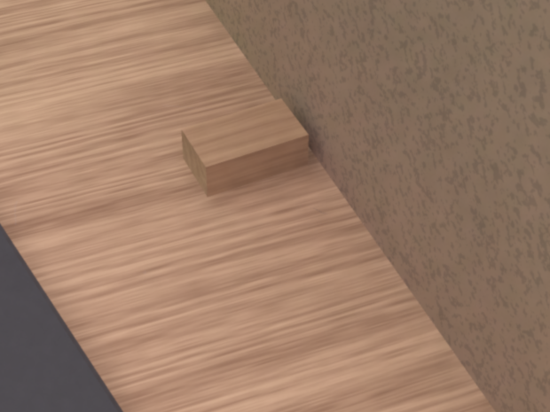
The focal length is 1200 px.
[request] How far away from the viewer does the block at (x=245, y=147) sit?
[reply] 0.487 m.
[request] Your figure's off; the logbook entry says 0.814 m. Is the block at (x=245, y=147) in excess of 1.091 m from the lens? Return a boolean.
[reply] False
